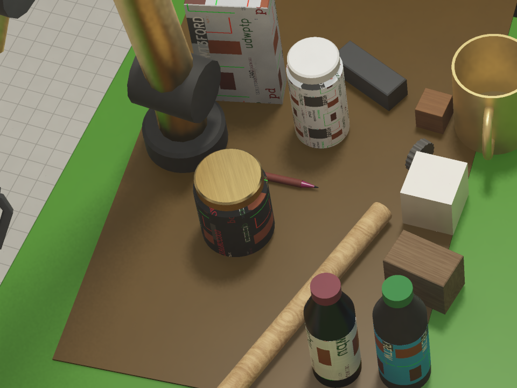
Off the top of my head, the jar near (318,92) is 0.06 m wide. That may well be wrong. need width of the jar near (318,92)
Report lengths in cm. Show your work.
Distance ≈ 230.4 cm
Opposite edges: (290, 96), (345, 89)
Apparent size = √((345 − 290)² + (96 − 89)²) = 55 px
Focal length ≈ 2140 px
Actual size = distance × apparent size ÷ focal length = 230.4 × 55 ÷ 2140 = 5.9 cm
